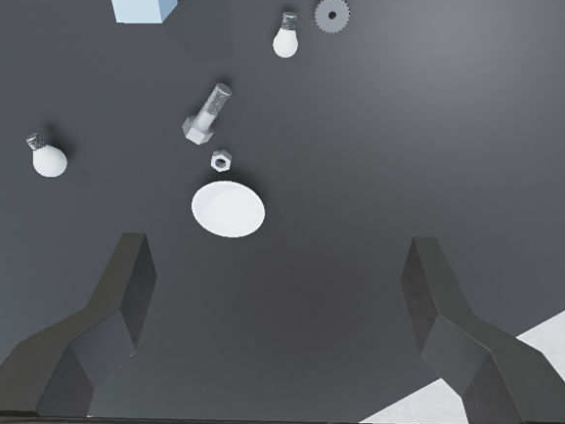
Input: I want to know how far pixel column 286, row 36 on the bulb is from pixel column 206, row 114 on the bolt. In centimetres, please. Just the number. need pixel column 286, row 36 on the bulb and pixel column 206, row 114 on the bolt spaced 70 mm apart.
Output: 10.4
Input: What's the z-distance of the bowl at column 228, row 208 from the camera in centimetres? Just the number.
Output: 49.9
